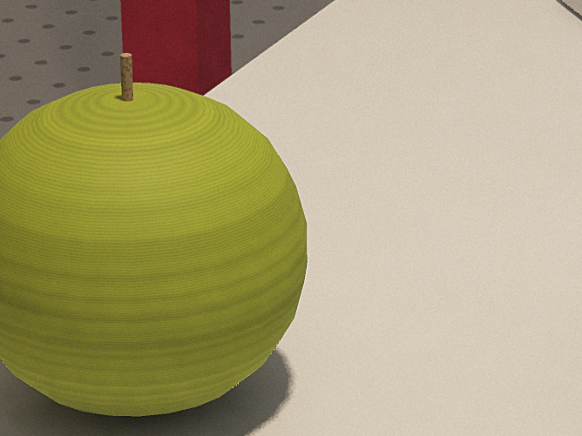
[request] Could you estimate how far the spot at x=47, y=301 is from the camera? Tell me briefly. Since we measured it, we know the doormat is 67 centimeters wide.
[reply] Estimated at 50 centimeters.
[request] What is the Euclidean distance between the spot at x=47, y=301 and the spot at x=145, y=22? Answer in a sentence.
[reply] The distance is about 152.1 centimeters.
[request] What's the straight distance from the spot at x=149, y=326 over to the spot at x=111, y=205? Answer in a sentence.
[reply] It's about 2.6 centimeters.
